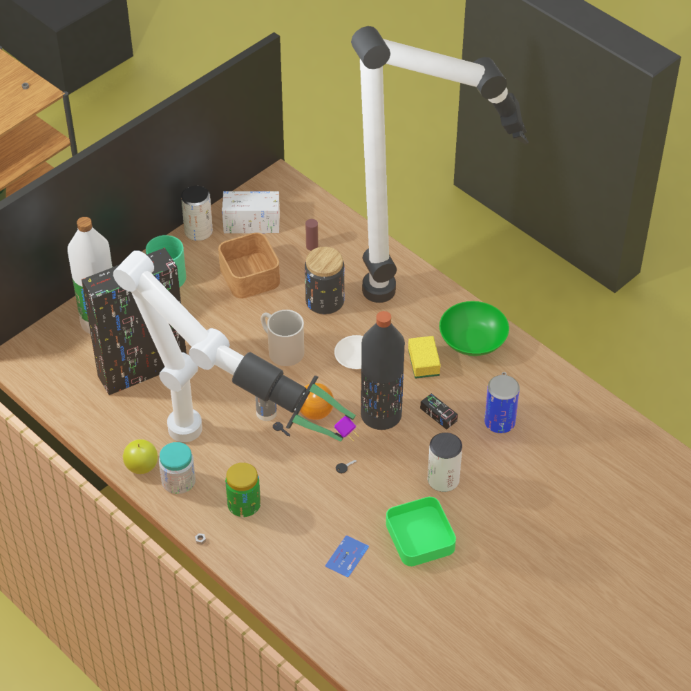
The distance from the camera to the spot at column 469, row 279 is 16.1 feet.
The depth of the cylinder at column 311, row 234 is 12.9 feet.
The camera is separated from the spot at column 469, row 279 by 16.1 feet.
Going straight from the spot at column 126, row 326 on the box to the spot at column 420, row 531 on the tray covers 2.4 feet.
